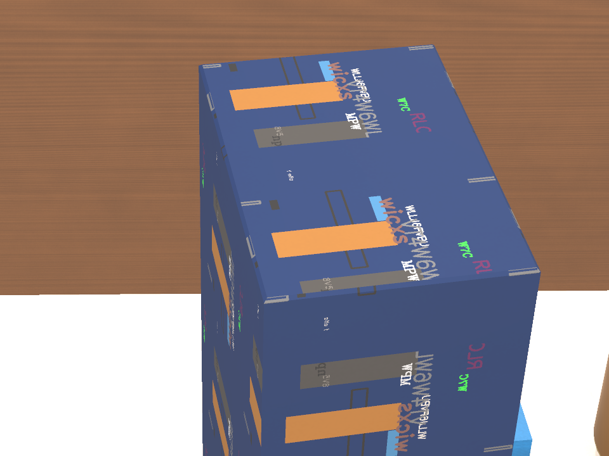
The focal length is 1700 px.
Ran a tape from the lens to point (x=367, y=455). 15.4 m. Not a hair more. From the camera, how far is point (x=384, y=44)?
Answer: roughly 37.2 inches
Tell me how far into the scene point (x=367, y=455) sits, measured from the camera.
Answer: Roughly 15.4 inches. The 15.4 m figure must have the wrong number or unit.
